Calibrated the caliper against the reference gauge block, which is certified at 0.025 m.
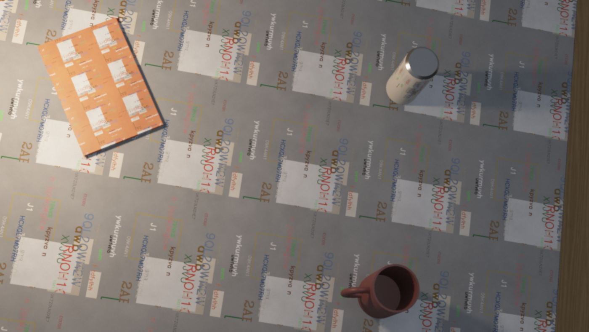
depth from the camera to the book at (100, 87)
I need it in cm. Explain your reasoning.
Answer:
Physical span: about 19.3 cm
Opposite edges: (77, 31), (124, 141)
Span in the image = sqrt((124 - 77)^2 + (141 - 31)^2) = 120 px
Focal length: about 960 px
Depth = focal length * physical span / span in the image = 960 * 19.3 / 120 = 154.4 cm
